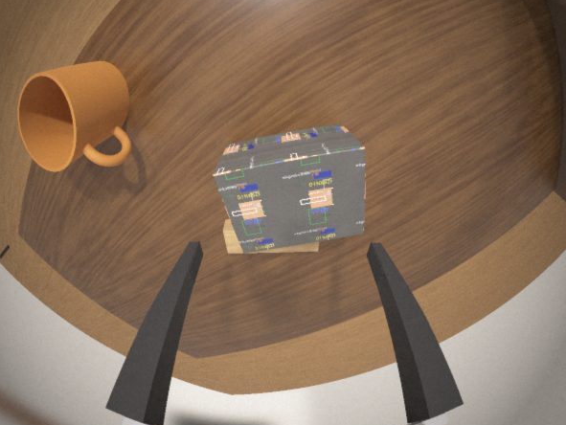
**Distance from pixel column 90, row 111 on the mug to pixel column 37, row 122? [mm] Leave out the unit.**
89

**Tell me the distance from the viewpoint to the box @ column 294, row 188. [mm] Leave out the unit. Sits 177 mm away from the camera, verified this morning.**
177

